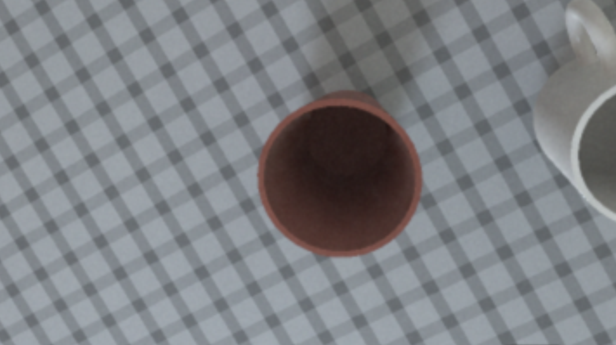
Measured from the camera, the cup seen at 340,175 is 19.2 inches away.
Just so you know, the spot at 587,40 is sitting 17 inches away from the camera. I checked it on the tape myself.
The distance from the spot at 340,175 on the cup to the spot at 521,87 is 4.3 inches.
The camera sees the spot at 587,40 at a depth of 17 inches.
